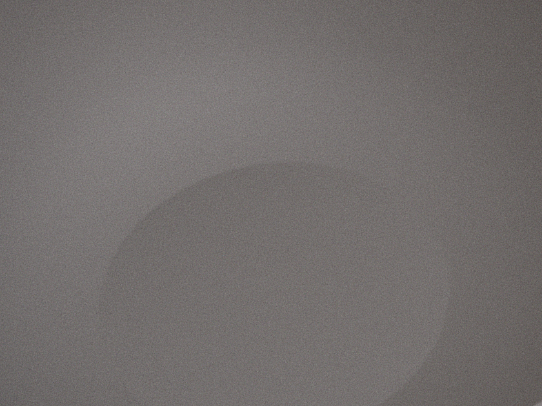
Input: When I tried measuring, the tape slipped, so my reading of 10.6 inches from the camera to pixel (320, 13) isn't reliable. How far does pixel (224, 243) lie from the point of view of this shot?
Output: Its depth is about 14.5 inches.
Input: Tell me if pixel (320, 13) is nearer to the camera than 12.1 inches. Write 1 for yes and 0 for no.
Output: 0
